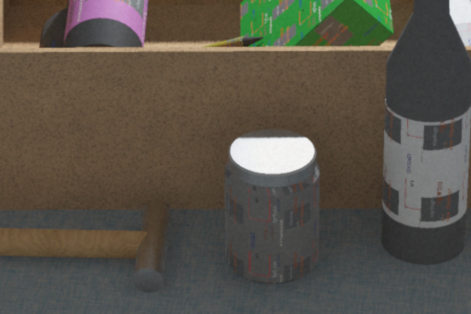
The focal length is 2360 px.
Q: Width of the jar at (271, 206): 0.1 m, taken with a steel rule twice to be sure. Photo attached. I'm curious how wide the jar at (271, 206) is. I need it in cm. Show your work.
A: True size ≈ 10.0 cm (given)
No estimate is needed, so the answer is 10.0 cm.
